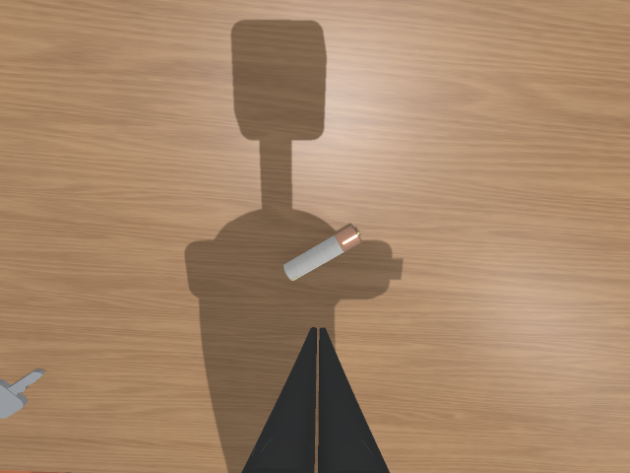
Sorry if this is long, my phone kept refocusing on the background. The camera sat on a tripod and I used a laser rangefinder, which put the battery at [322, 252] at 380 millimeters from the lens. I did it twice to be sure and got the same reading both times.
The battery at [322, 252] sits 380 millimeters from the camera.
